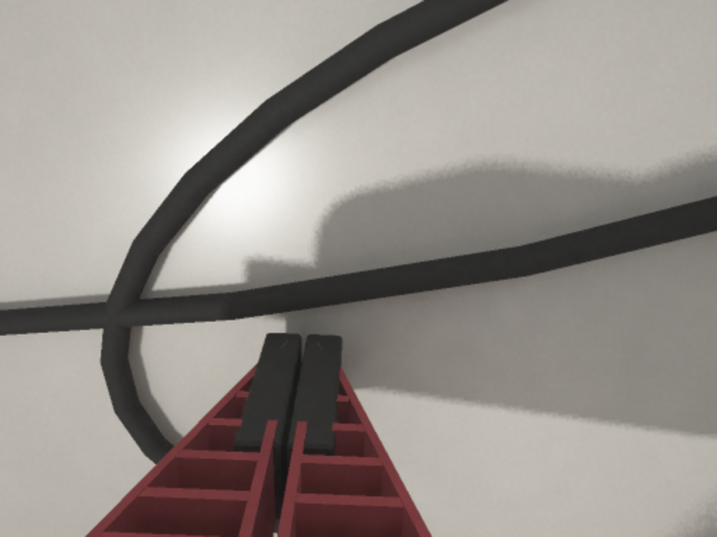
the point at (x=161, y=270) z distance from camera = 12cm.
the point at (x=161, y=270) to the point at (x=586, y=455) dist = 10cm.
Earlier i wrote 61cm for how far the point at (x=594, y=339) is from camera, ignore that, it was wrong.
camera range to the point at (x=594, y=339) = 11cm.
